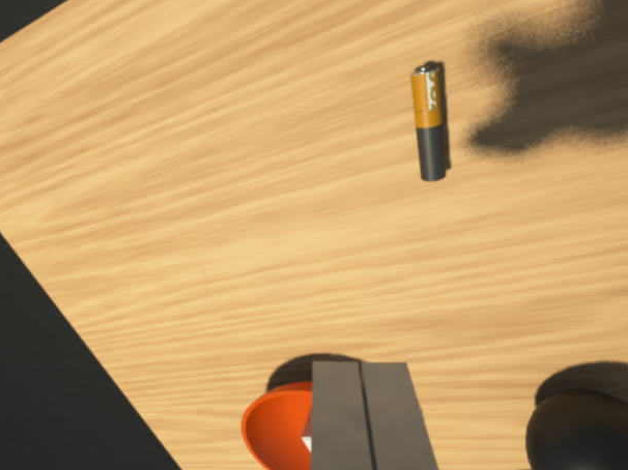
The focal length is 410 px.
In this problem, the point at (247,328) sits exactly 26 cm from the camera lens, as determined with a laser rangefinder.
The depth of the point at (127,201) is 23 cm.
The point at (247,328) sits 26 cm from the camera.
